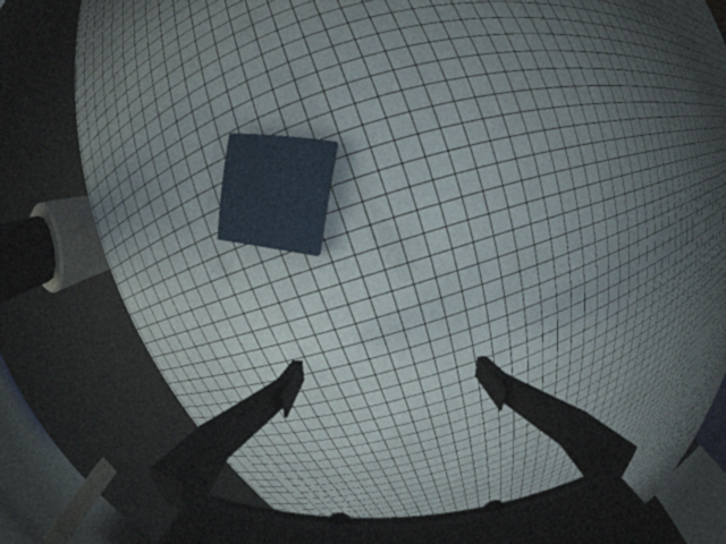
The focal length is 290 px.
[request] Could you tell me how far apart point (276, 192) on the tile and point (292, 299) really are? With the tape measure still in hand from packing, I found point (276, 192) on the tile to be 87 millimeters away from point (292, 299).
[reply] From point (276, 192) on the tile to point (292, 299) it is 87 millimeters.
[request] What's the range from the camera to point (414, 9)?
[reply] The range from the camera to point (414, 9) is 158 millimeters.
